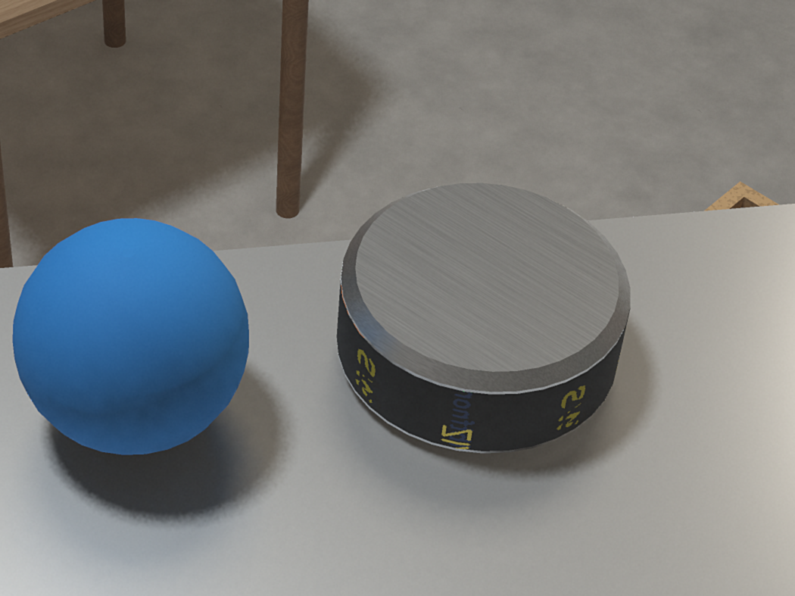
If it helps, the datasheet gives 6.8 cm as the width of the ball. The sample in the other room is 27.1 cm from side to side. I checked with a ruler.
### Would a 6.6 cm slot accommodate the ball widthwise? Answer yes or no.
No.

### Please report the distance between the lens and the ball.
55.1 cm.

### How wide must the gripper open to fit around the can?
8.6 cm.

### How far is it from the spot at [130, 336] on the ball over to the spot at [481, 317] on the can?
11 cm.

